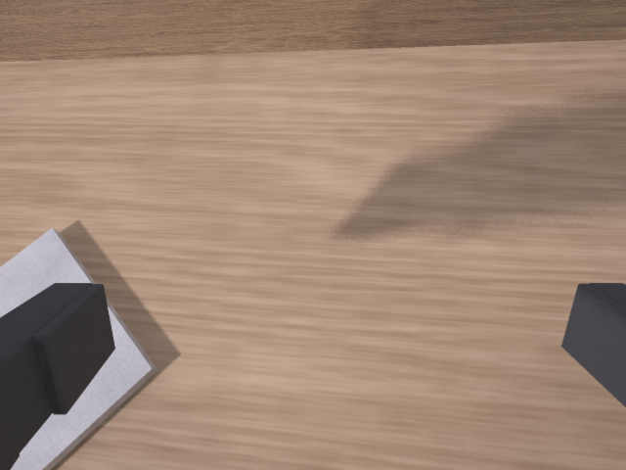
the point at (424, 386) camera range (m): 0.107
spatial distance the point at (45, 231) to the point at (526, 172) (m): 0.178
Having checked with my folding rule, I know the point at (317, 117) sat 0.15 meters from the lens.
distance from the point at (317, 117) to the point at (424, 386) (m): 0.102
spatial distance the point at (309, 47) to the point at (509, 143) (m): 1.122
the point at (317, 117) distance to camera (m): 0.15
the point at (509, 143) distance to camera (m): 0.134
